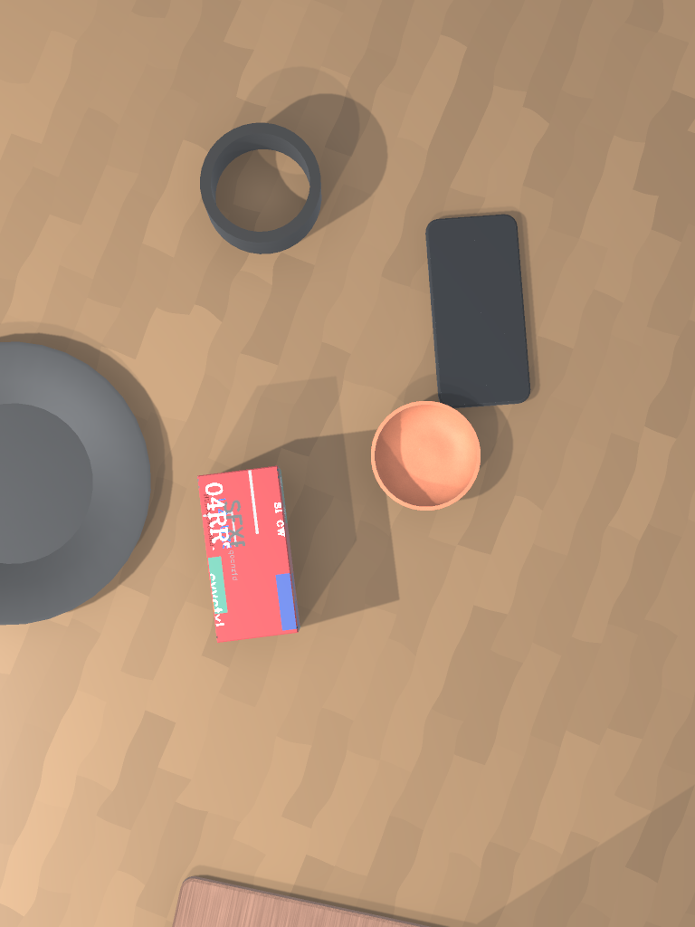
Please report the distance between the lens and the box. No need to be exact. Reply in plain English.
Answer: 116 cm from the camera.
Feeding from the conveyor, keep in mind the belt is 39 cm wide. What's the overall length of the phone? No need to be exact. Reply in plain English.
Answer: Estimated 15 cm.
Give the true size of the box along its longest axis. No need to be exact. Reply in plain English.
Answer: 12 cm or so.
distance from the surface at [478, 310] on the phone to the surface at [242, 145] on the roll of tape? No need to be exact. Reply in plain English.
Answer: Roughly 23 cm.
